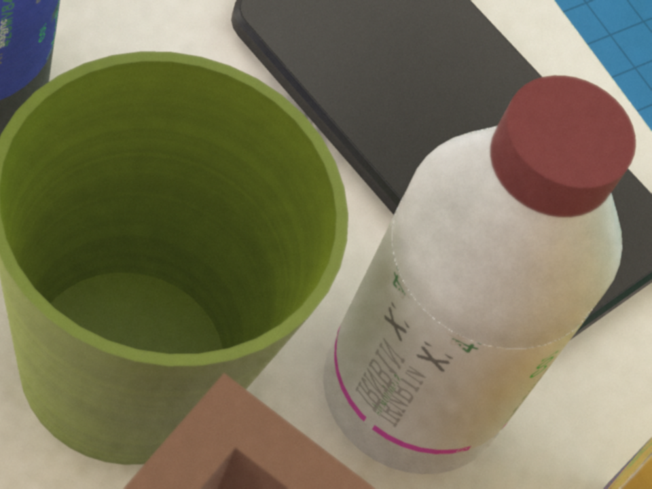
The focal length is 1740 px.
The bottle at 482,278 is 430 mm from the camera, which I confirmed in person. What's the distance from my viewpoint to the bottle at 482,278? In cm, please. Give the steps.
Depth = 43.0 cm (your figure)
Answer: 43.0 cm
